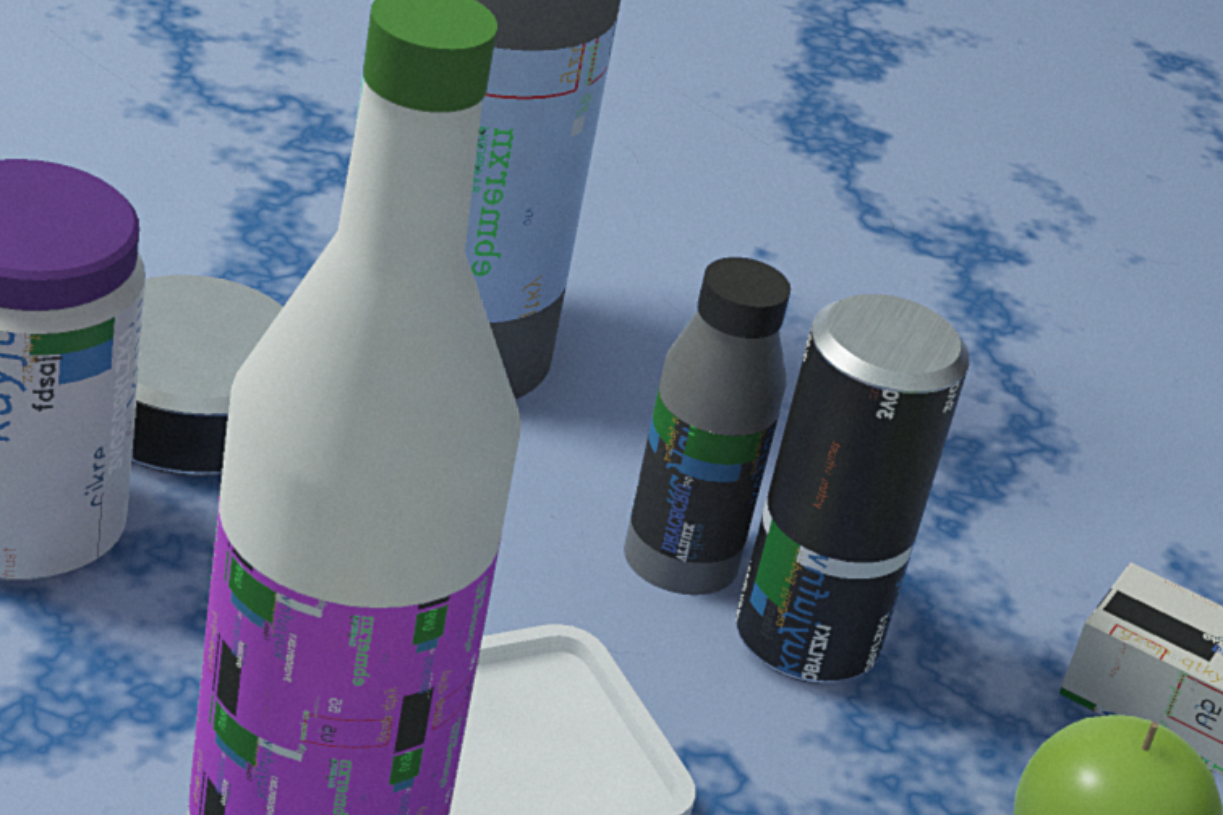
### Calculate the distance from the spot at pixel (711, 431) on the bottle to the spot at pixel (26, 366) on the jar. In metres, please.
Approximately 0.23 meters.

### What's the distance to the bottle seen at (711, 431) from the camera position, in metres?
About 0.925 meters.

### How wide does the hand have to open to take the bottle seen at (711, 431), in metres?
Around 0.042 meters, I'd say.

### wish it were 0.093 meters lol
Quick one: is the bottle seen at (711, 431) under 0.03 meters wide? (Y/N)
N

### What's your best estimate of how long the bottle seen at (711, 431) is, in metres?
Maybe 0.126 meters.

